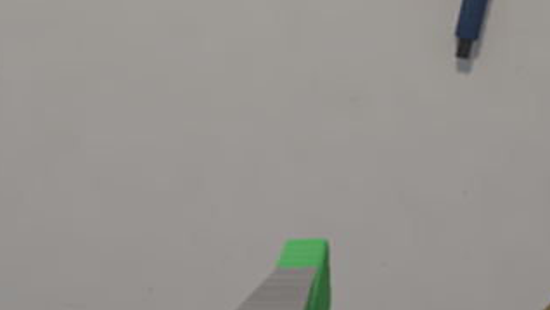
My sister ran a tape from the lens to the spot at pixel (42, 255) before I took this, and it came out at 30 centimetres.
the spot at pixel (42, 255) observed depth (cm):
30
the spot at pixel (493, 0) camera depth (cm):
20.3
